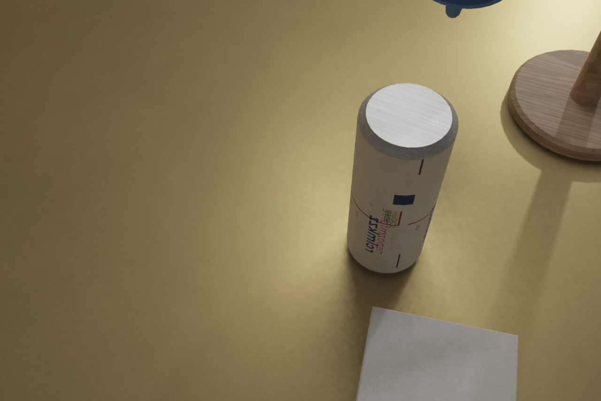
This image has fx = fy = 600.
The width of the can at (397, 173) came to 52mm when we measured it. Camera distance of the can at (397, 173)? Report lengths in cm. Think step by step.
Physical span = 5.2 cm (given)
Edge pixels: (353, 165), (439, 191)
Apparent span = √((439 - 353)² + (191 - 165)²) = 90 px
Distance = focal length × physical span / apparent span = 600 × 5.2 / 90 = 34.7 cm
